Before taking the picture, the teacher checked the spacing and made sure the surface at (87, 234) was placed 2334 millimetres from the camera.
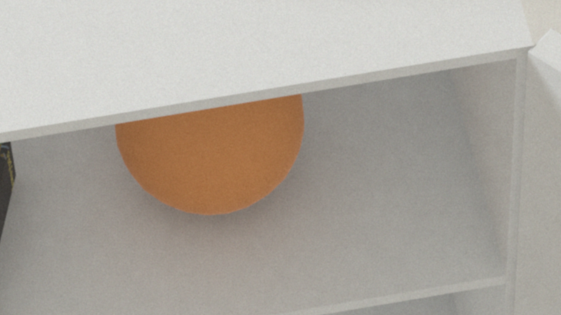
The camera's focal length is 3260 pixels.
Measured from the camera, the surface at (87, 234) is 2334 millimetres away.
